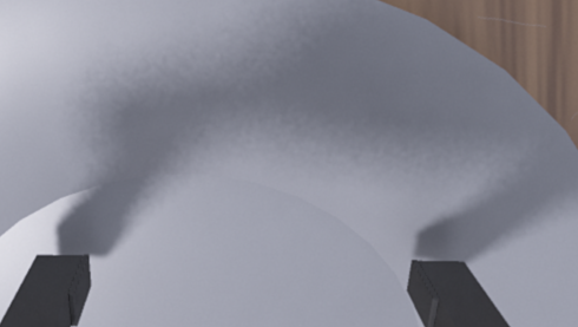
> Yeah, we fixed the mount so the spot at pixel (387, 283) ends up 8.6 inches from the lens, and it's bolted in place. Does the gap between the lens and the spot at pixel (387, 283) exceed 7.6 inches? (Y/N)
Y.
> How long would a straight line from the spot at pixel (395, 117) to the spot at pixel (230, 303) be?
3.6 inches.
